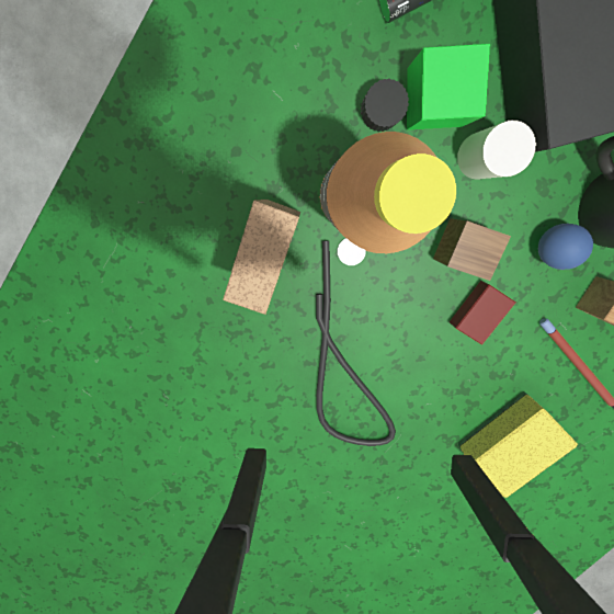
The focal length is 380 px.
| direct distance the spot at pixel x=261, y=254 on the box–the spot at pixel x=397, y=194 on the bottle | 13.6 cm. |
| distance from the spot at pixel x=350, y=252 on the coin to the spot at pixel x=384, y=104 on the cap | 12.3 cm. |
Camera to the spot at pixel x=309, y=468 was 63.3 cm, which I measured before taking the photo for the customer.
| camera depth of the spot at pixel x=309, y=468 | 63.3 cm. |
